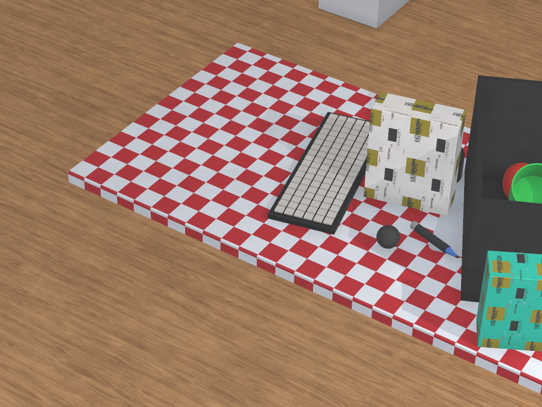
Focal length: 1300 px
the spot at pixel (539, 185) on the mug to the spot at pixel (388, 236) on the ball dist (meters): 0.31
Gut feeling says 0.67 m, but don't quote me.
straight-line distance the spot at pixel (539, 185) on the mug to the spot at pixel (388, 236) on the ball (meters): 0.31
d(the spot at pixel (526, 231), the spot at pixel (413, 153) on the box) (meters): 0.31
